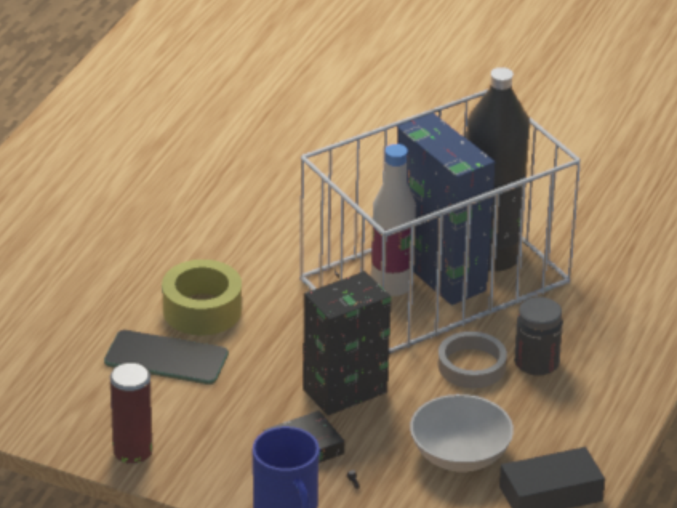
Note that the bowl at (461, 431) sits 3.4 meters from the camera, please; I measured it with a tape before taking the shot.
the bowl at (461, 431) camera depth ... 3.4 meters
